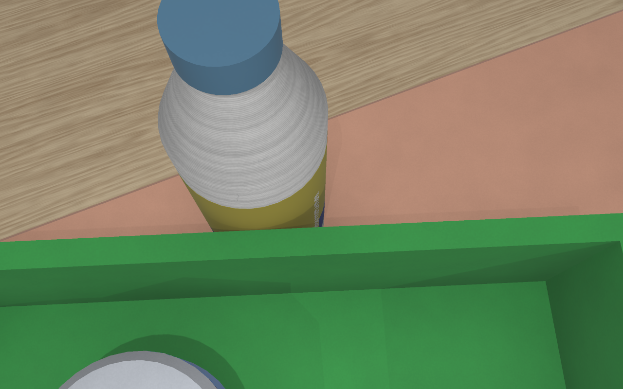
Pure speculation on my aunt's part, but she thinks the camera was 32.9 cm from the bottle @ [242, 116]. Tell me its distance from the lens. 15.5 cm
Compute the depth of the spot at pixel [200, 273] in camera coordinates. 22.6 cm
